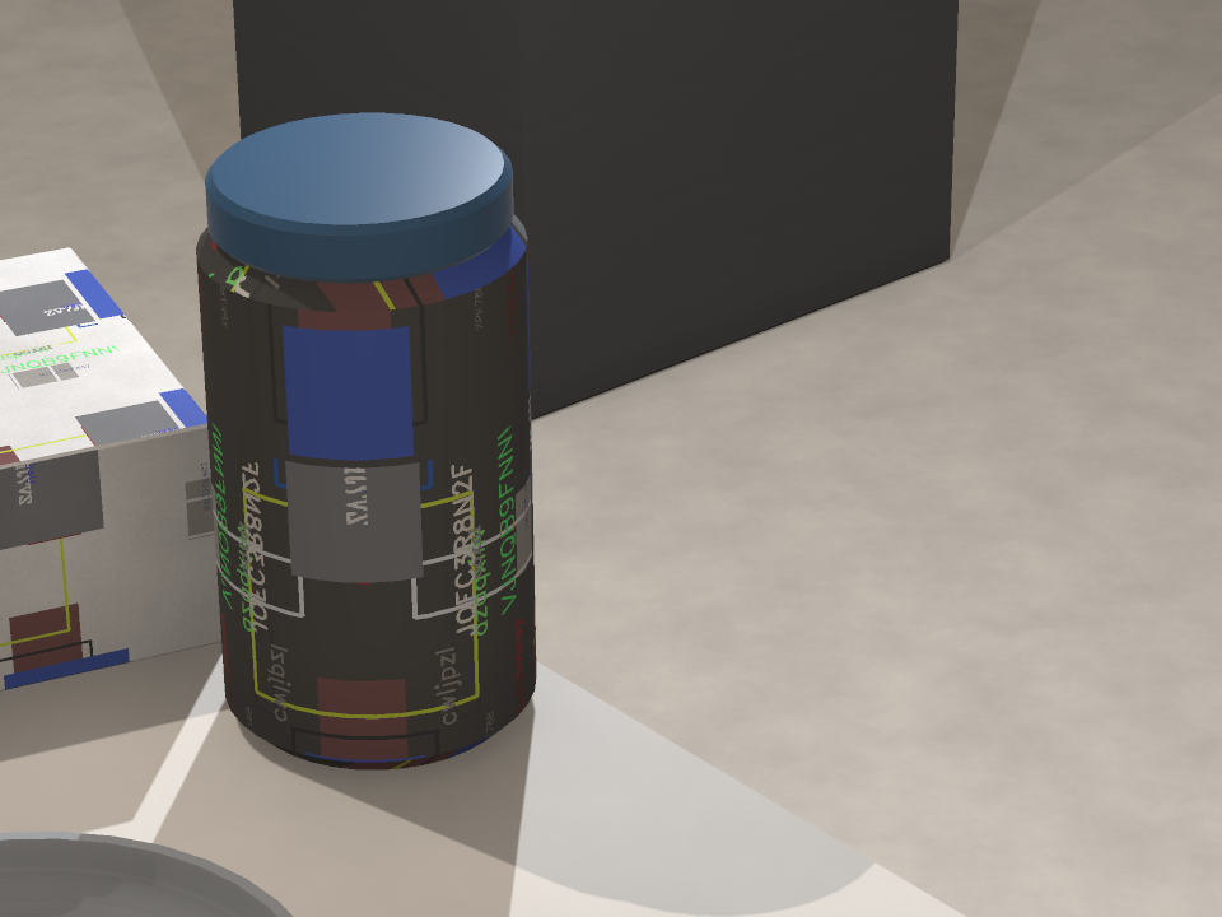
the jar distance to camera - 874 mm
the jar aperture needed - 79 mm
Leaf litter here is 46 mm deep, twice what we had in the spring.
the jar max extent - 163 mm
